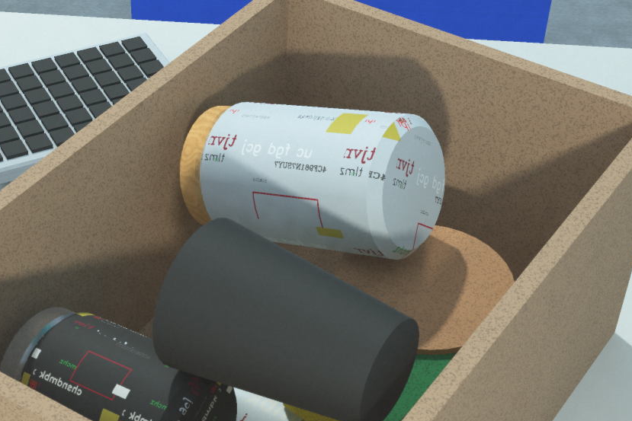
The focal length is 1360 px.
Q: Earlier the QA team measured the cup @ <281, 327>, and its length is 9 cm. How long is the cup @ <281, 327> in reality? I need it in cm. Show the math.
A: Real size = 9.0 cm (from the question)
So the length is 9.0 cm.
